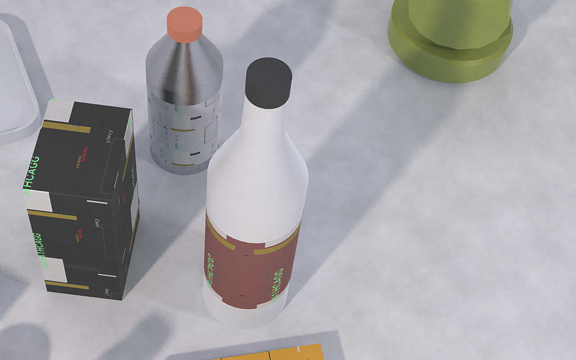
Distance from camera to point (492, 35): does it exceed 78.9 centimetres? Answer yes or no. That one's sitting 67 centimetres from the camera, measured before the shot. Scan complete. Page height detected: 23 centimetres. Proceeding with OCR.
No
